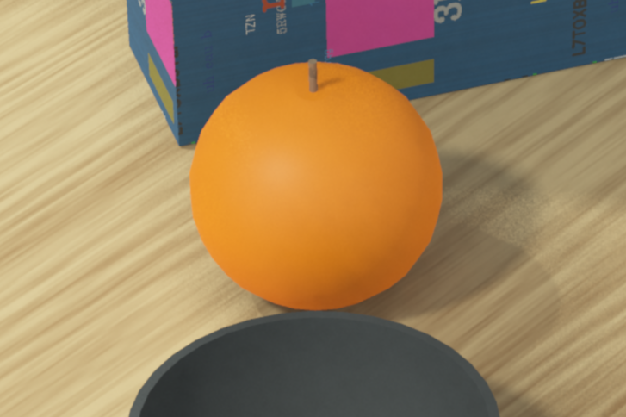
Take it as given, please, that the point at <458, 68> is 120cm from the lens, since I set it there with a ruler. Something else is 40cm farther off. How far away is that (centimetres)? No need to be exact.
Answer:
That comes to 160cm.
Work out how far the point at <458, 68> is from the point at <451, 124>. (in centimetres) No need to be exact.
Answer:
It comes to 2cm.
